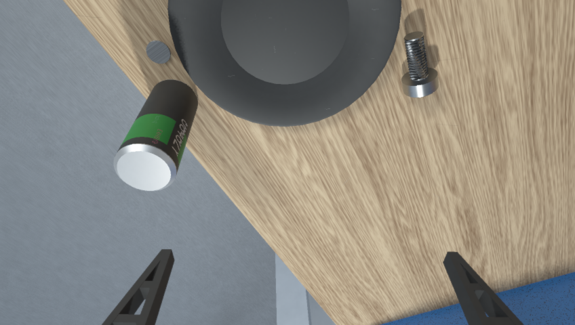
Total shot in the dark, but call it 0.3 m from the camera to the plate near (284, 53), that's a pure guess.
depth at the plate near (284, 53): 0.379 m
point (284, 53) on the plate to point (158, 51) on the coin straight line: 0.134 m
